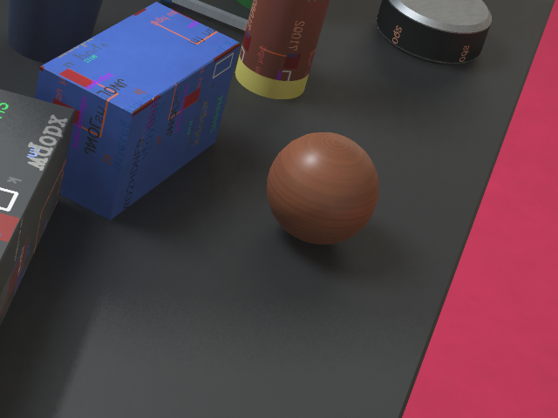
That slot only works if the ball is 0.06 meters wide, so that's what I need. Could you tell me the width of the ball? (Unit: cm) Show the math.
Depth ~ 87.3 cm
Opposite edges: (267, 188), (378, 188)
Size in the image = 378 - 267 = 111 px
Focal length ~ 1500 px
Physical size = depth * size in the image / focal length = 87.3 * 111 / 1500 = 6.5 cm
